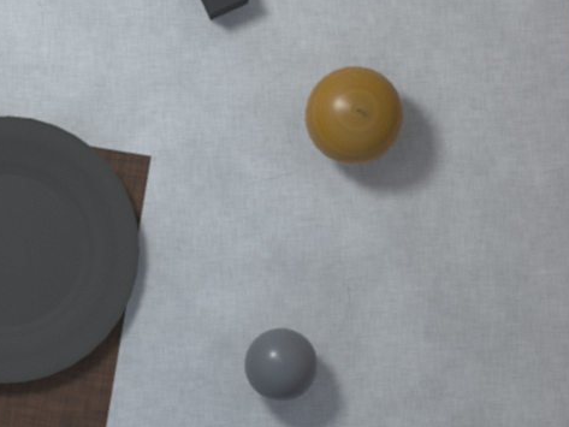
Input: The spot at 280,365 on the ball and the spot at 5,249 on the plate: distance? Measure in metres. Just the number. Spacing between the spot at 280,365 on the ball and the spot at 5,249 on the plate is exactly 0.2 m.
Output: 0.2
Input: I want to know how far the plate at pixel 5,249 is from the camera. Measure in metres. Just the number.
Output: 1.7
